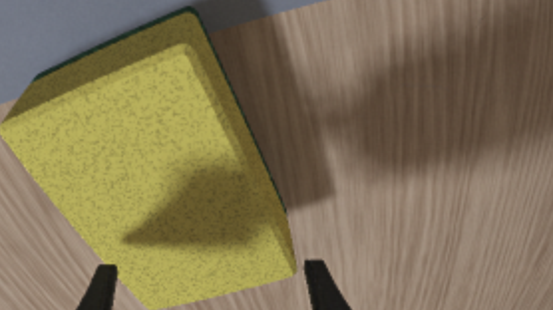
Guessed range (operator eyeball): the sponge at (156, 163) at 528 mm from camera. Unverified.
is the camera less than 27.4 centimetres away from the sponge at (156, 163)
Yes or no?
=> Yes.
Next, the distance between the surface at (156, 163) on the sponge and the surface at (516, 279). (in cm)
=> 26.7
